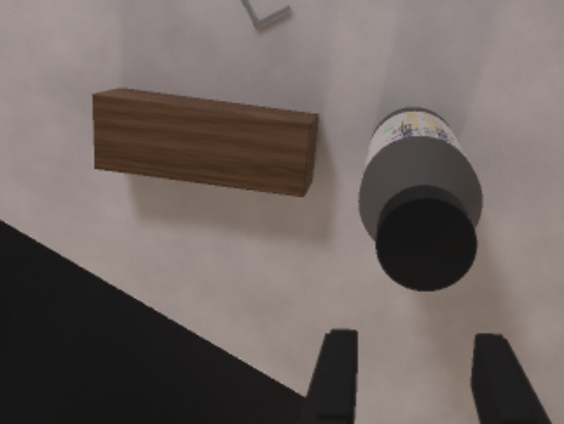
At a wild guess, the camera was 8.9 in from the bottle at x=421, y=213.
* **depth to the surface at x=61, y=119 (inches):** 11.7
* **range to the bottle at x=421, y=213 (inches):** 5.6
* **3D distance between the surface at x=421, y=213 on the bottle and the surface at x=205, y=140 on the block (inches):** 5.5
